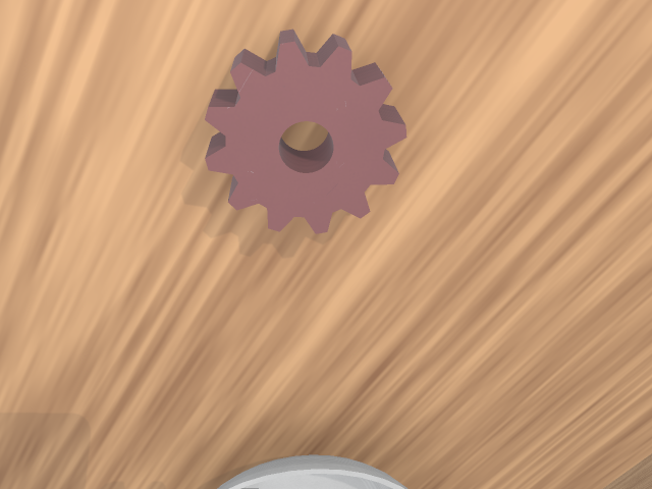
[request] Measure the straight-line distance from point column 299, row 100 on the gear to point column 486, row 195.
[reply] 74 millimeters
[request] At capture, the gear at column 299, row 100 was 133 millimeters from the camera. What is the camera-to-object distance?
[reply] 133 millimeters
